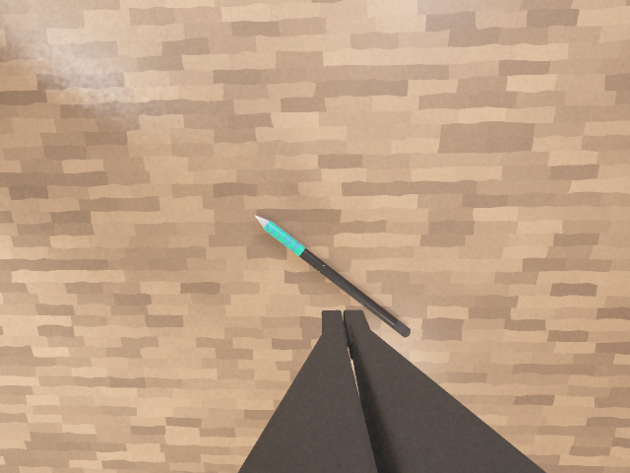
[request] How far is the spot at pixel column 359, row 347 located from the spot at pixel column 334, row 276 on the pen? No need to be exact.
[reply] The distance from the spot at pixel column 334, row 276 on the pen to the spot at pixel column 359, row 347 is 10 centimetres.
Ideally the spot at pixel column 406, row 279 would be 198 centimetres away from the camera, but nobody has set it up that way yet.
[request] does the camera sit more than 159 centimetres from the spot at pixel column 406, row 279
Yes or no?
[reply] no
